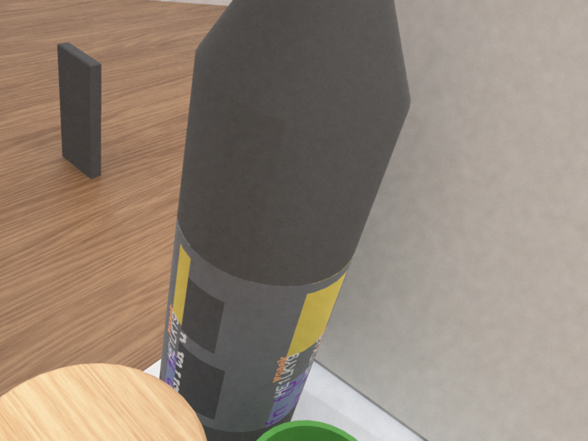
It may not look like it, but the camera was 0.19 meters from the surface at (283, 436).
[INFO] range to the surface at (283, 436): 0.19 meters
